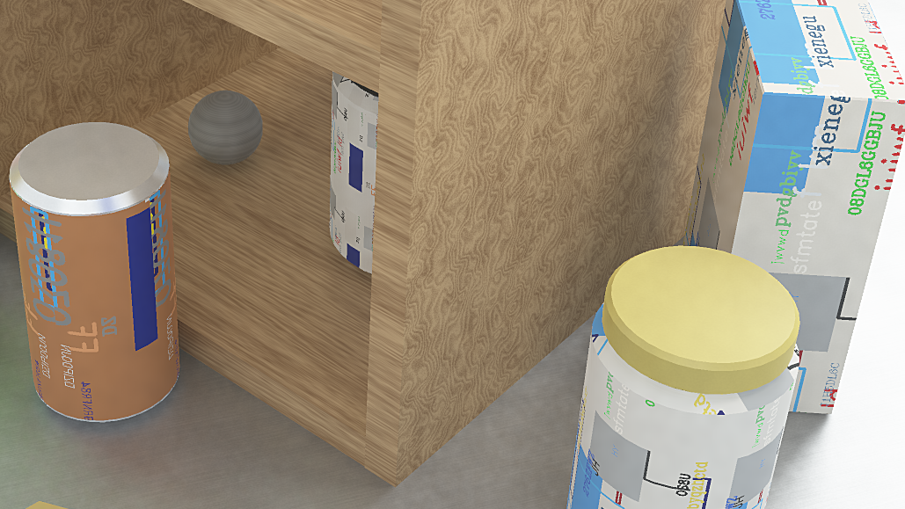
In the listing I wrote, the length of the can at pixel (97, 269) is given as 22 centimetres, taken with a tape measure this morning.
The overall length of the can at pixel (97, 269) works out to 22 centimetres.
